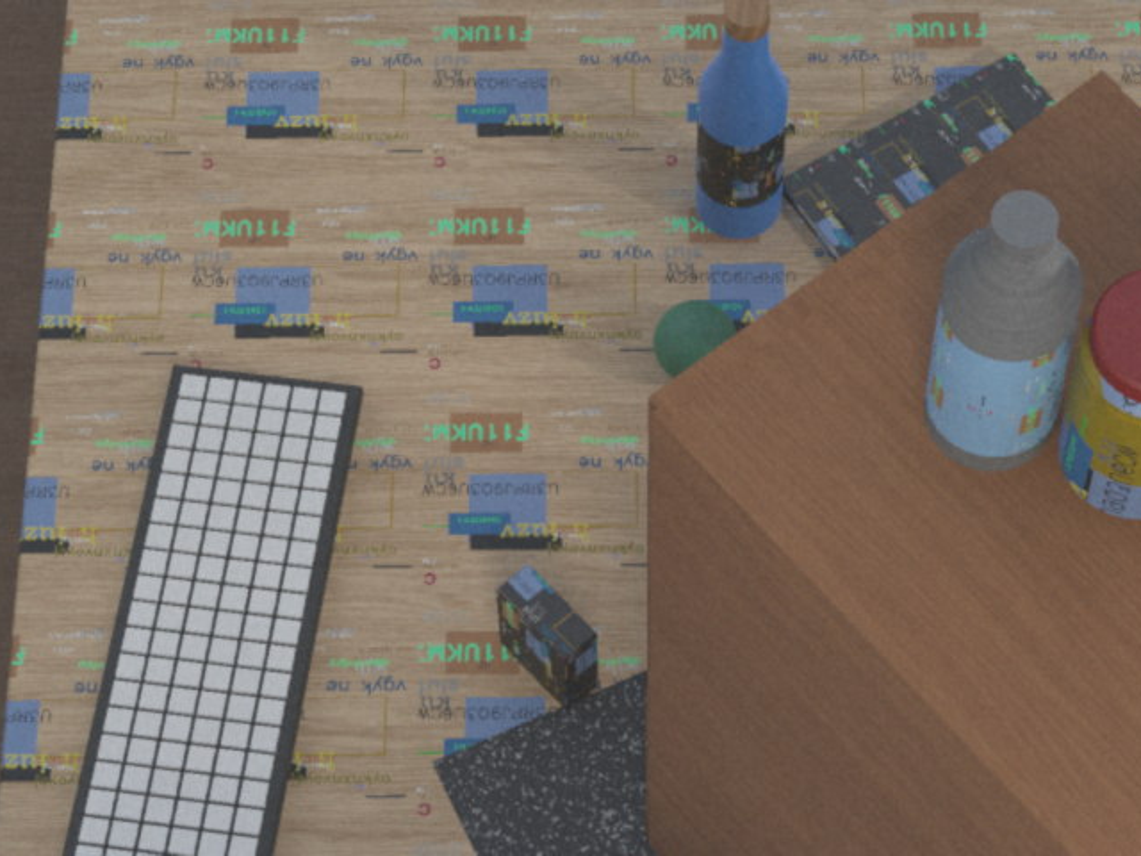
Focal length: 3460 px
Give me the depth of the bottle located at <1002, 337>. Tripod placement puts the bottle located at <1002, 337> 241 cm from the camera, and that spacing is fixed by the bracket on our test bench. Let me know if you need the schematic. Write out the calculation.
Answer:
Depth = 241.0 cm (given)
So the depth is 241.0 cm.
